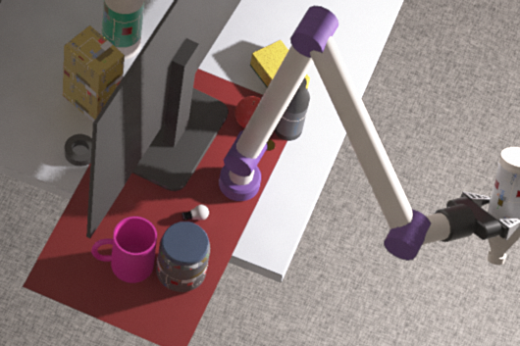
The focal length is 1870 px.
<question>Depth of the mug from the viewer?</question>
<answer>Its depth is about 3.37 meters.</answer>
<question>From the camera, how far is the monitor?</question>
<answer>Somewhere near 3.33 meters.</answer>
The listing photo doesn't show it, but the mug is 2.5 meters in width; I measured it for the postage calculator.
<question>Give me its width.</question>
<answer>It looks closer to 0.11 meters, so I'd double-check that 2.5 meters.</answer>
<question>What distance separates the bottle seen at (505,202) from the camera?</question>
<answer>Close to 3.07 meters.</answer>
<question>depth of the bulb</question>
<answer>Depth: 3.39 meters.</answer>
